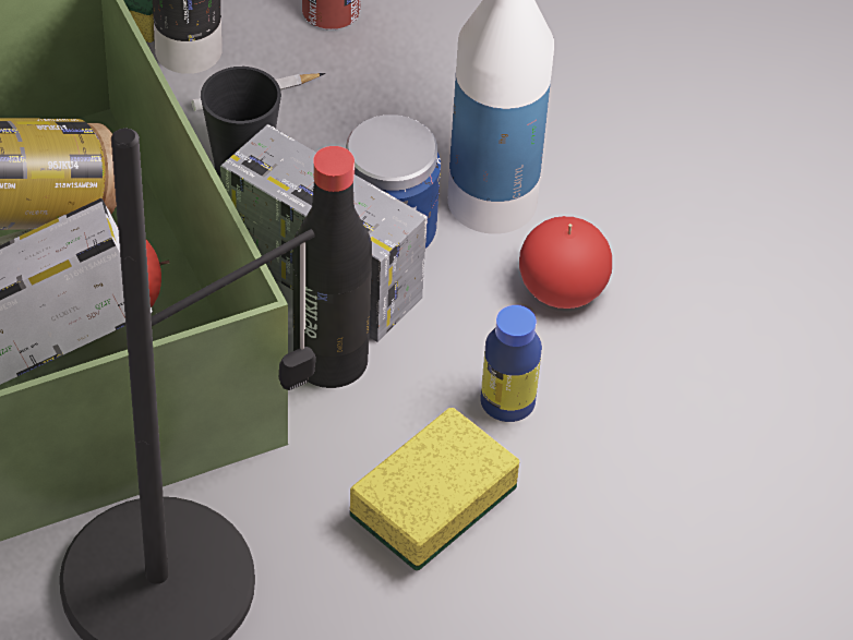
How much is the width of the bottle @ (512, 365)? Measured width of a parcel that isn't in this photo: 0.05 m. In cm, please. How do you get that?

Distance: about 187.7 cm
Endpoints: (483, 360), (539, 366)
Apparent span = sqrt((539 - 483)^2 + (366 - 360)^2) = 56 px
Focal length: about 2460 px
Real span = distance * apparent span / focal length = 187.7 * 56 / 2460 = 4.3 cm
